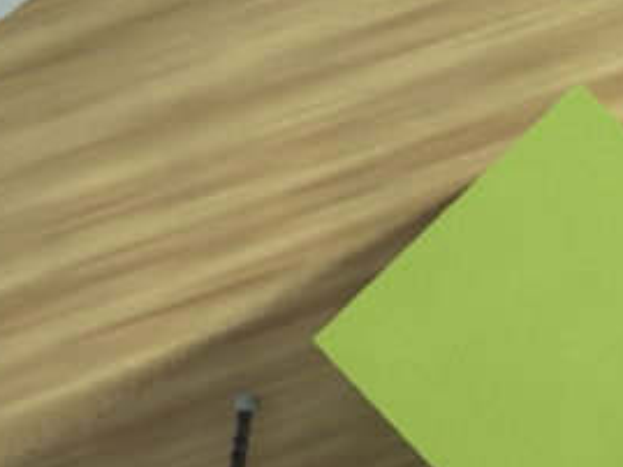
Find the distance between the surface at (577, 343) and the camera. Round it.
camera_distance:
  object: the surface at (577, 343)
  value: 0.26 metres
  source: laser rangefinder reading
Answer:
0.26 metres.
